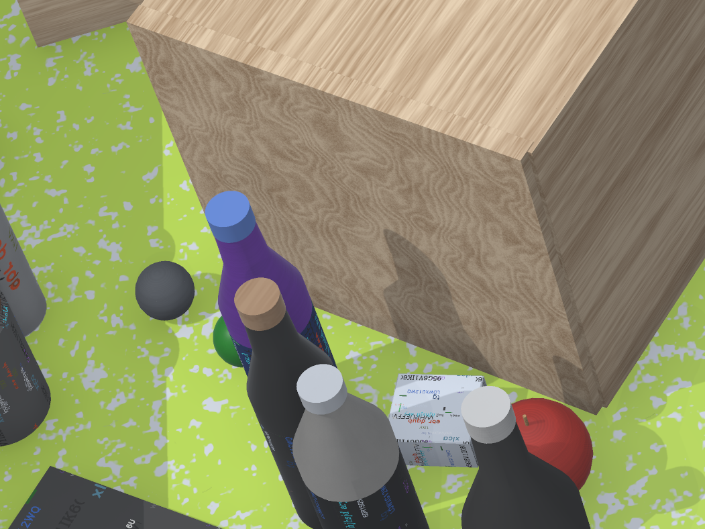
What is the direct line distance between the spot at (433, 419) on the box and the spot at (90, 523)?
0.25 meters
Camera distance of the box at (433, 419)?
2.6 meters
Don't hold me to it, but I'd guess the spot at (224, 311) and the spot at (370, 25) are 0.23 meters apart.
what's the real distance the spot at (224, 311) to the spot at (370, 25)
0.22 meters
